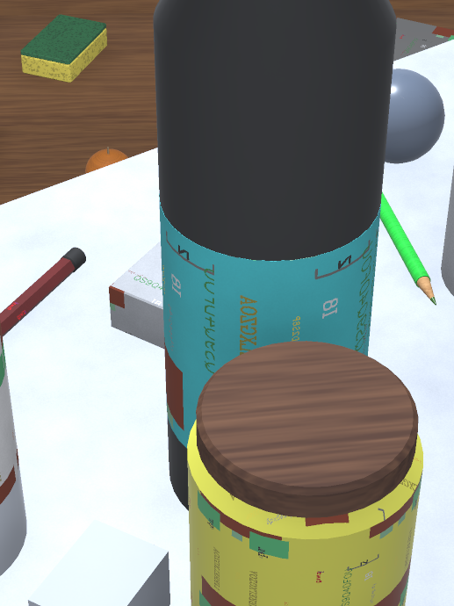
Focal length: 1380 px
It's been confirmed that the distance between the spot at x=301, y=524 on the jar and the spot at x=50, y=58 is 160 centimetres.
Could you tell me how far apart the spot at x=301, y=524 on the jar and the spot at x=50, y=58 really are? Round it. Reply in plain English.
Straight line: 160 centimetres.
